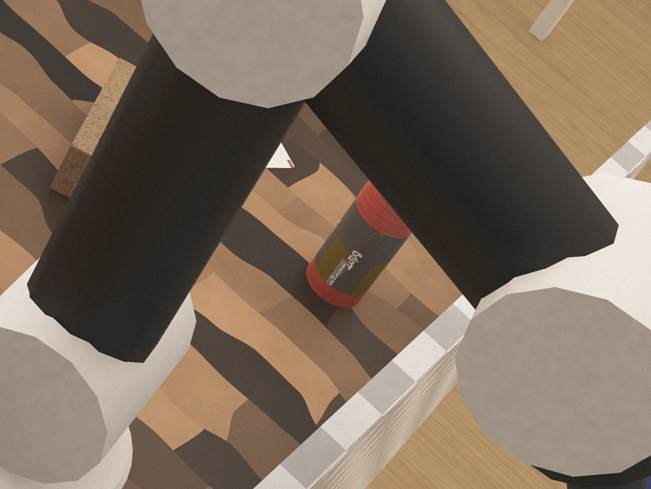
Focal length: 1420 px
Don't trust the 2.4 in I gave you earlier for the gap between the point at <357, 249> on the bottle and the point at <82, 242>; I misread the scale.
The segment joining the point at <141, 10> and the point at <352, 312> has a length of 13.9 in.
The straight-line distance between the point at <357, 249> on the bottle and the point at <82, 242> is 15.5 in.
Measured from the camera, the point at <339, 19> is 23 in away.
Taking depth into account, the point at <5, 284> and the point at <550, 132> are 92.2 in apart.
